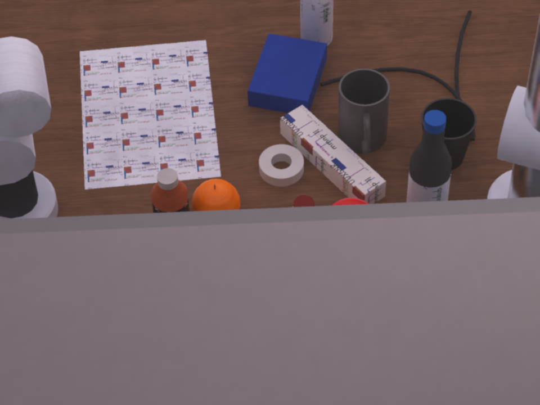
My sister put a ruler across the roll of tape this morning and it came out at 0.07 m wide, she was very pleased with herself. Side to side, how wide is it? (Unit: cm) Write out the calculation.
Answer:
Actual size = 7.0 cm (your figure)
There's nothing to calculate: the width is 7.0 cm.
